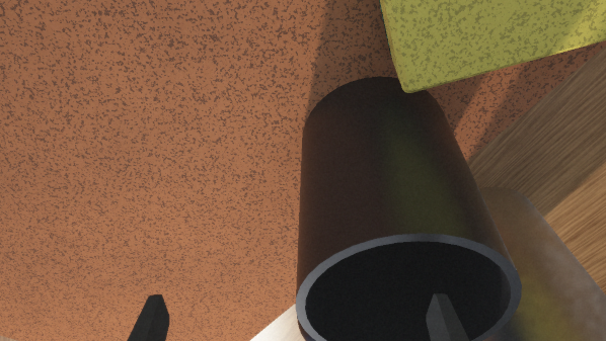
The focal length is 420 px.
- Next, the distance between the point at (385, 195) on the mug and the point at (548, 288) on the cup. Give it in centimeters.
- That's roughly 8.7 centimeters.
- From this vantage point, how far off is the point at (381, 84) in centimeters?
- Looks like 17.1 centimeters.
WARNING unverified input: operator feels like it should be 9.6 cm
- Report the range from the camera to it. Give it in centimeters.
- Somewhere near 17.1 centimeters.
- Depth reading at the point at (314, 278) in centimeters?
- Somewhere near 12.1 centimeters.
